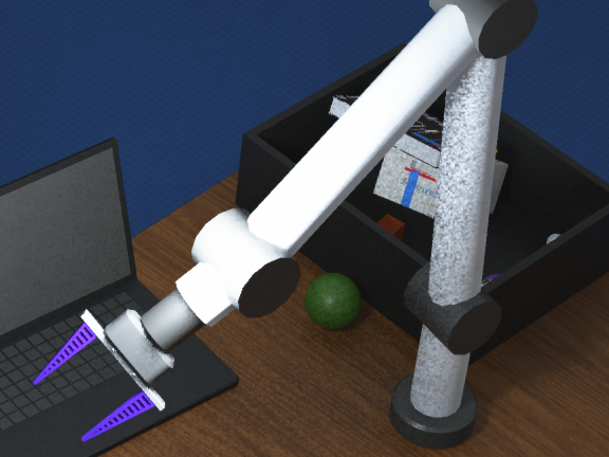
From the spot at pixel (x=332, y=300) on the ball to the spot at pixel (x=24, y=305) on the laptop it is 0.38m.
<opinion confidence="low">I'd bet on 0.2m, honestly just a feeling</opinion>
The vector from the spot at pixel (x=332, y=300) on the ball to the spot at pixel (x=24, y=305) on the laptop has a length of 0.38m.
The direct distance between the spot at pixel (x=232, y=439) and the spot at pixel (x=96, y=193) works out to 0.35m.
